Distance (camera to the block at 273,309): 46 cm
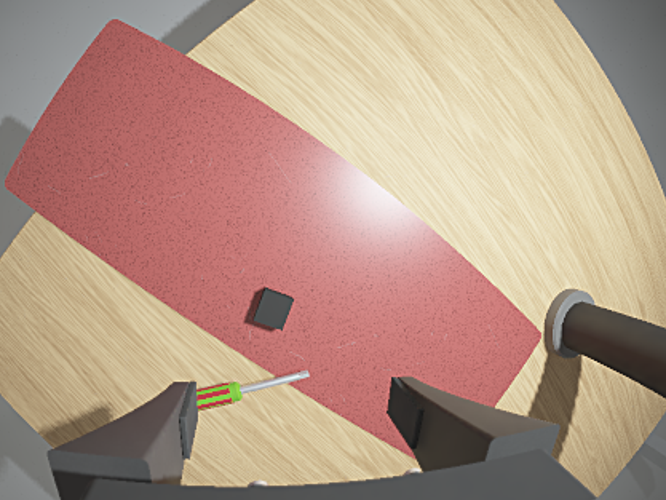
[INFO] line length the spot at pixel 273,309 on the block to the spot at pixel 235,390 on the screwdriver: 11.3 cm
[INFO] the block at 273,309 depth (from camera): 46 cm
